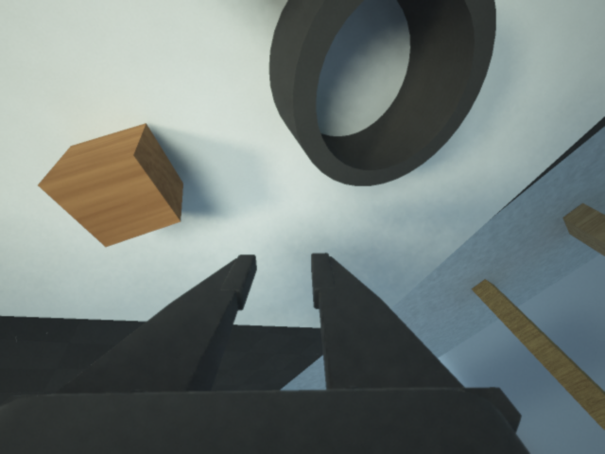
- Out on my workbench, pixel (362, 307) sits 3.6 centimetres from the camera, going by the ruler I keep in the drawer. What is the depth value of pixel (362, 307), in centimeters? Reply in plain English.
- The camera depth at pixel (362, 307) is 3.6 centimetres.
